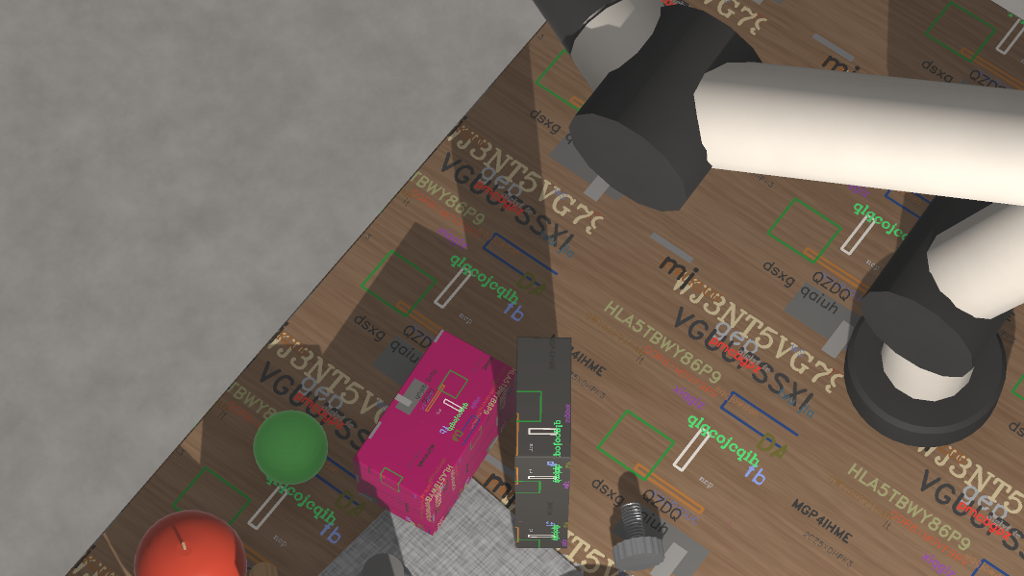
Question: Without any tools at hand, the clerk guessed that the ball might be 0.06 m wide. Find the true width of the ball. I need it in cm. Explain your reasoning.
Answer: Depth ≈ 204.4 cm
Endpoints: (254, 447), (327, 447)
Size in pixels = 327 − 254 = 73 px
Focal length ≈ 2700 px
True size = depth × size in pixels ÷ focal length = 204.4 × 73 ÷ 2700 = 5.5 cm
